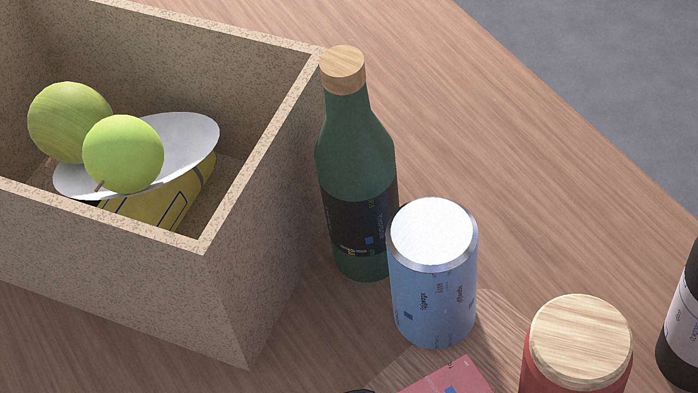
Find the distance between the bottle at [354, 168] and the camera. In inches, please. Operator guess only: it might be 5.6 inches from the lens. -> The bottle at [354, 168] sits 25.7 inches from the camera.
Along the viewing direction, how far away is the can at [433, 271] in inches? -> The range from the camera to the can at [433, 271] is 24.8 inches.
